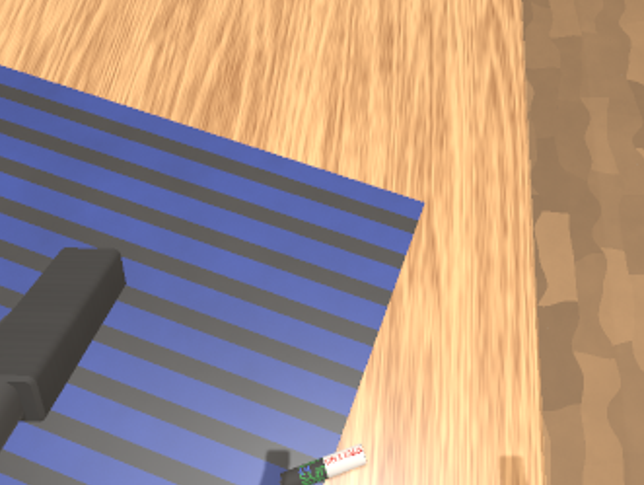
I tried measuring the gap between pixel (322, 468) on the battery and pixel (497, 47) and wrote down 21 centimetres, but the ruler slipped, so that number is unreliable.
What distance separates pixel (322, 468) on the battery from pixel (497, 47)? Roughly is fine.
About 32 centimetres, straight-line.
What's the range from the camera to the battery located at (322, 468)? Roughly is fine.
Depth: 36 centimetres.
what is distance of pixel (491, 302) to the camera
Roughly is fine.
That's 40 centimetres.
